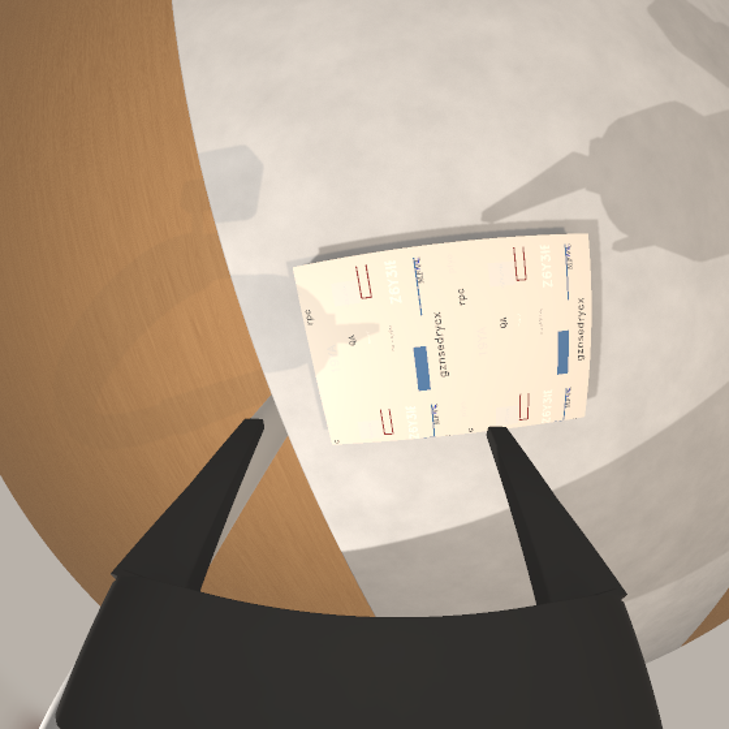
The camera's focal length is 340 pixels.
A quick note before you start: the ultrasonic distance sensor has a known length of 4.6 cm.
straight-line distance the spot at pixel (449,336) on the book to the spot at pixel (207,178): 22 cm
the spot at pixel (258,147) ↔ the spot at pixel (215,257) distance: 91.3 cm
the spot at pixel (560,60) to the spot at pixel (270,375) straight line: 34.7 cm
